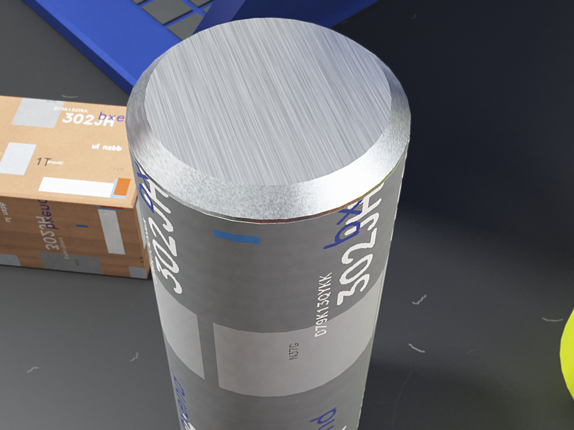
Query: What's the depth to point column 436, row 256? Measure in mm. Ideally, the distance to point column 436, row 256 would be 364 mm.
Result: 299
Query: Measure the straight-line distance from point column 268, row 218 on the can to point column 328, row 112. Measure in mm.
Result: 24
